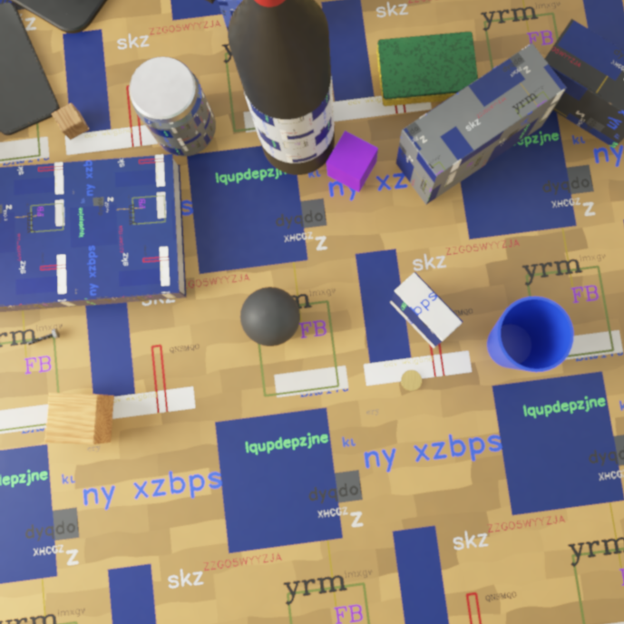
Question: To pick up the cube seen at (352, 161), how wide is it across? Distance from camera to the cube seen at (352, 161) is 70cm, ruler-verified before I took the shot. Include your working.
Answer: Distance from the camera ≈ 70.0 cm, as given
Edge pixels: (333, 150), (370, 171)
Apparent size = √((370 - 333)² + (171 - 150)²) = 43 px
Focal length ≈ 690 px
Real size = distance from the camera × apparent size / focal length = 70.0 × 43 / 690 = 4.4 cm
